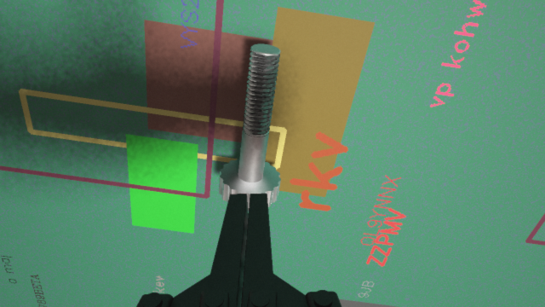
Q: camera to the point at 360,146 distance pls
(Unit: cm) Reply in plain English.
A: The camera is separated from the point at 360,146 by 24.7 cm.
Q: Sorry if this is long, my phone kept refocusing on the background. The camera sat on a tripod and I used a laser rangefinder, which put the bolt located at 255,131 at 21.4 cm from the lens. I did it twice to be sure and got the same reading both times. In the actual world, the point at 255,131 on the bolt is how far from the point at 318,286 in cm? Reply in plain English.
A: Between the point at 255,131 on the bolt and the point at 318,286, the distance is 17.1 cm.
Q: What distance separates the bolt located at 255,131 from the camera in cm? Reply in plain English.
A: Seen from the camera, the bolt located at 255,131 lies at a depth of 21.4 cm.
